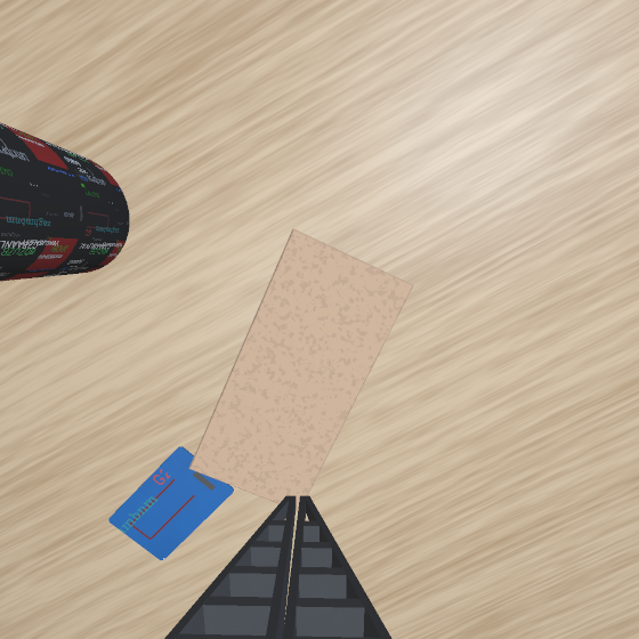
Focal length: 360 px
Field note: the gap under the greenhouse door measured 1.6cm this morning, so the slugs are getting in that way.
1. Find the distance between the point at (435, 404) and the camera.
Roughly 26.6cm.
